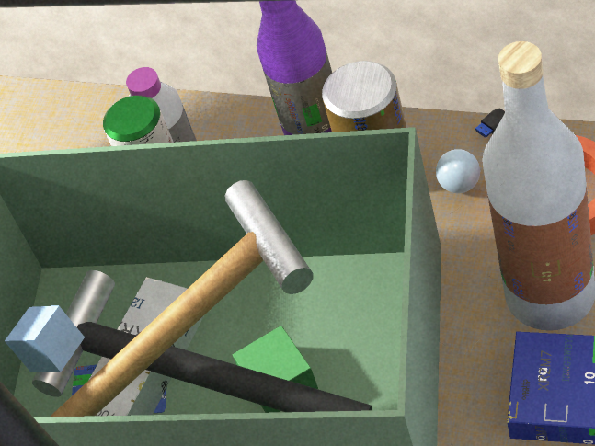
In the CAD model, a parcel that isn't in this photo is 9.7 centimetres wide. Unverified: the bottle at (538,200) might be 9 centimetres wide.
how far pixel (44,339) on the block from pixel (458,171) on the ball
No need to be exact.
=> 40 centimetres
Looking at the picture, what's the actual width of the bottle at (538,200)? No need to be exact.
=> Something like 7 centimetres.
